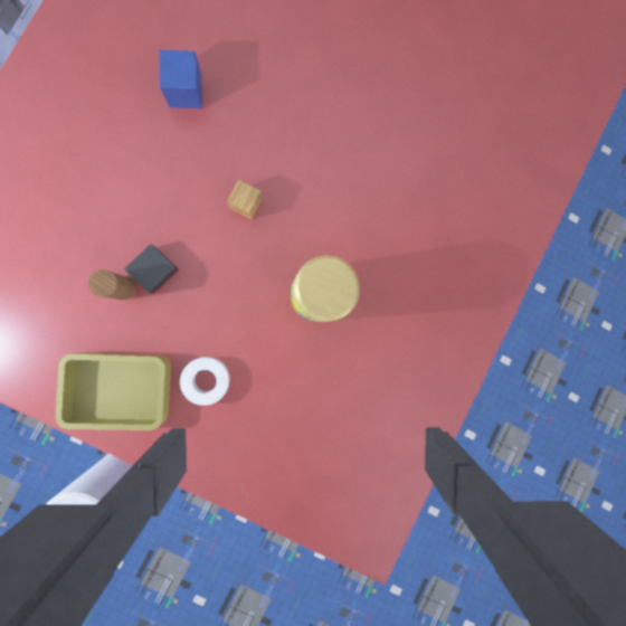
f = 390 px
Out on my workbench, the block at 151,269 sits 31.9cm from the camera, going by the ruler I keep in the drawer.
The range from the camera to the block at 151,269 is 31.9cm.
